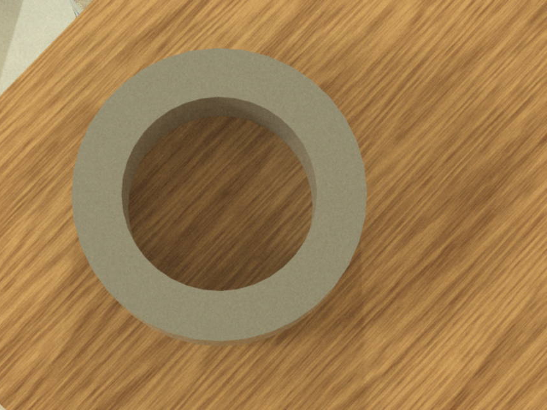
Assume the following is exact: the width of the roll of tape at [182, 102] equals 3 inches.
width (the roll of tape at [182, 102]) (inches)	3
